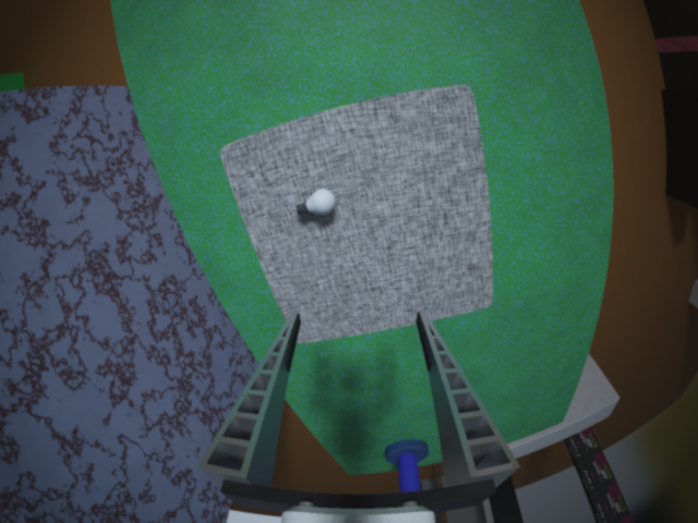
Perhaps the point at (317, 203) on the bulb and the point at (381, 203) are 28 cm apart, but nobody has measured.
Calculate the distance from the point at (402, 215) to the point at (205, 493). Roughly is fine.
That's roughly 78 cm.
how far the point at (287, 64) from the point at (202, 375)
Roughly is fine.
75 cm
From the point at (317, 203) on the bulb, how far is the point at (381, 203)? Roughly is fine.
Looks like 7 cm.
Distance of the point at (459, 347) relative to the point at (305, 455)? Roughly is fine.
Roughly 228 cm in a straight line.
